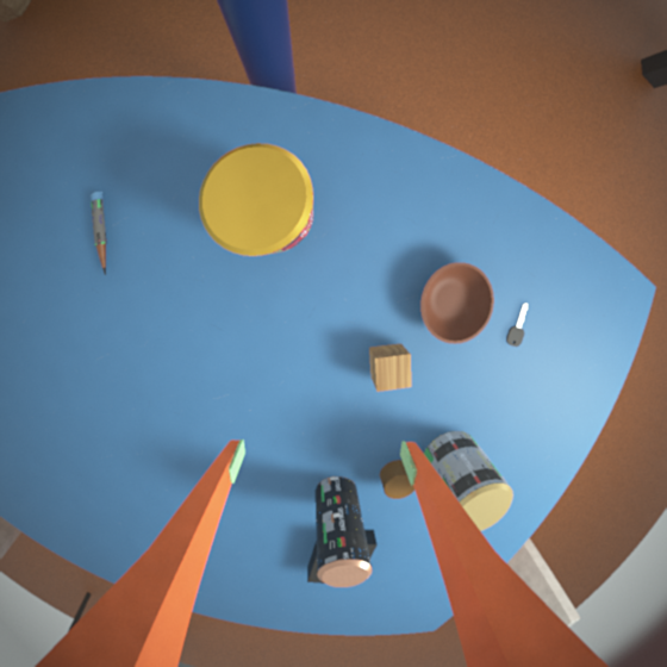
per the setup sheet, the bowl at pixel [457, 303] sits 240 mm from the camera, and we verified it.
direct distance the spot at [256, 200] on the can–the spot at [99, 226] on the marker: 165 mm
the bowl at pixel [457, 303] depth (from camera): 240 mm
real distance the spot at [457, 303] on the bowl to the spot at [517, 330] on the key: 68 mm
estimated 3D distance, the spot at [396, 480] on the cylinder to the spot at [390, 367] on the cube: 112 mm
